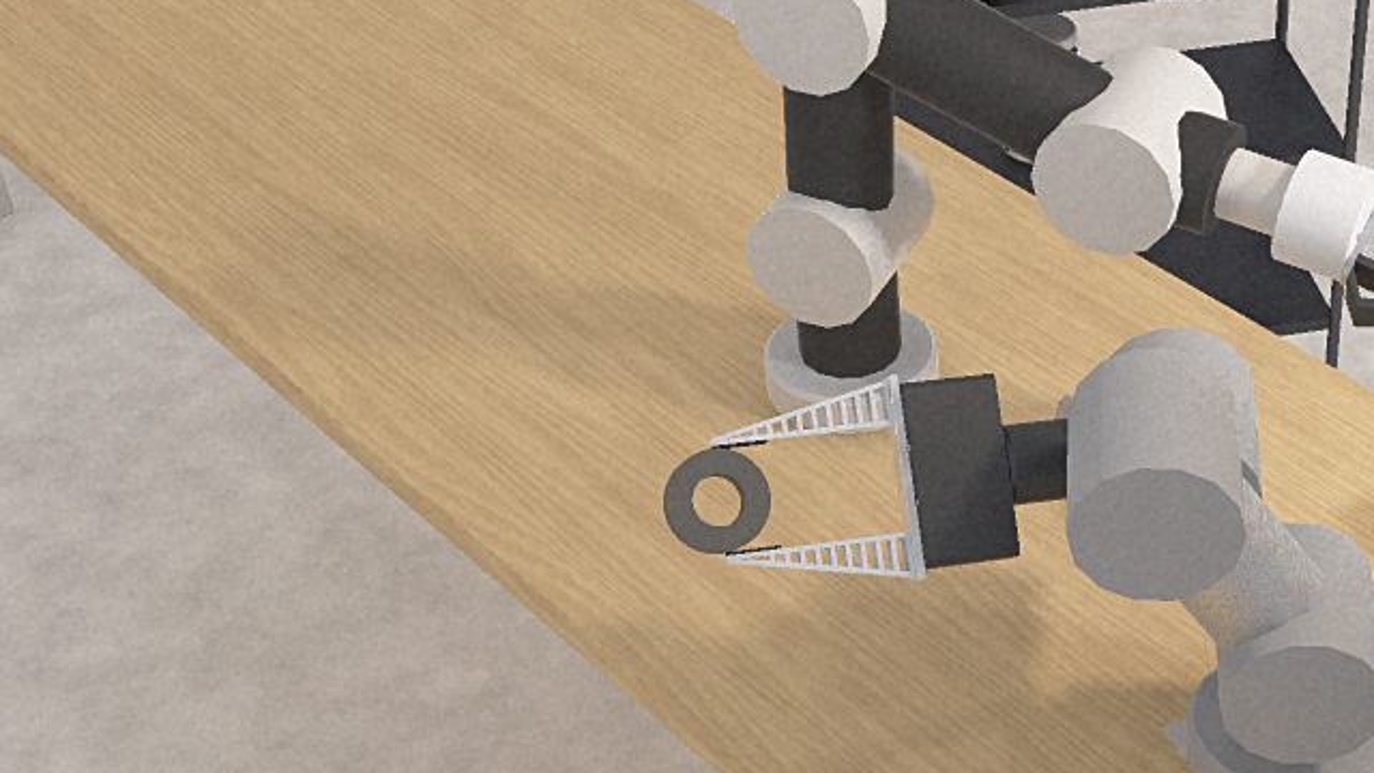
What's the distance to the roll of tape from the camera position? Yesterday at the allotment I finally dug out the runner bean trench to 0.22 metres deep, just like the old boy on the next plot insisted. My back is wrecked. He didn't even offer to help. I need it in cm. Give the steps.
Actual size: about 6.3 cm
Edges: (664, 501), (769, 501)
Apparent size = 769 - 664 = 105 px
Focal length: about 2410 px
Depth = focal length * actual size / apparent size = 2410 * 6.3 / 105 = 144.6 cm
